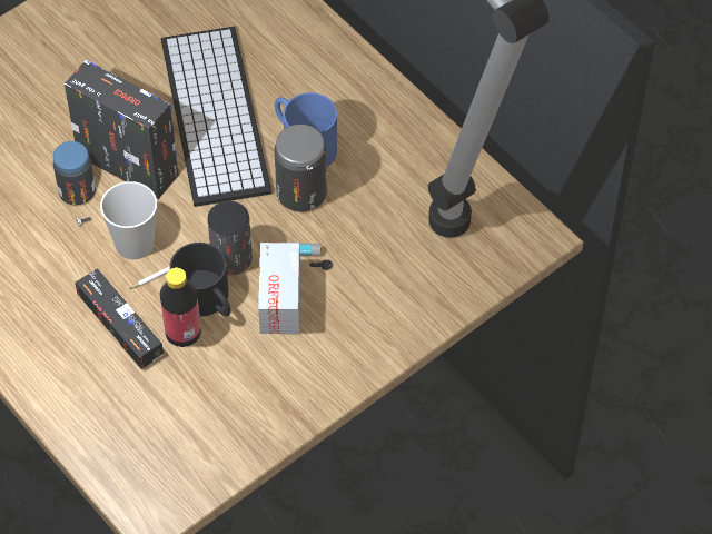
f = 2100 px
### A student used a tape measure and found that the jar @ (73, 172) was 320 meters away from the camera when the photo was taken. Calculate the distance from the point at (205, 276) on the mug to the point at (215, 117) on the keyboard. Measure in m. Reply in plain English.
Approximately 0.31 meters.

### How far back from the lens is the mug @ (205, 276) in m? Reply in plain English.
The camera is 3.37 meters from the mug @ (205, 276).

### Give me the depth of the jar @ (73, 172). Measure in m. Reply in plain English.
320 meters can't be right. It looks like about 3.38 meters.

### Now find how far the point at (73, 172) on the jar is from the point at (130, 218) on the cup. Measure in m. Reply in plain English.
0.12 meters or so.

